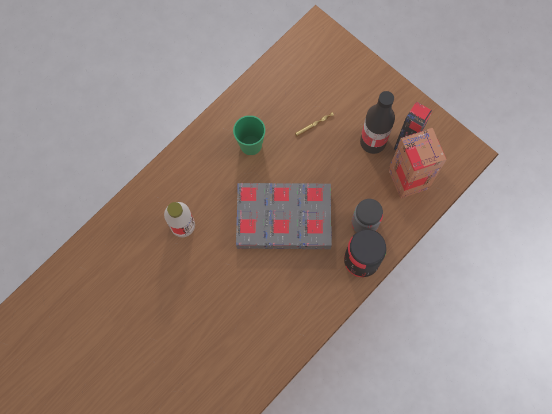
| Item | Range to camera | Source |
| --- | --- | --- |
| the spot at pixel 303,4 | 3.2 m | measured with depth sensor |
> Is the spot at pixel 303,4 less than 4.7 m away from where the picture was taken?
yep
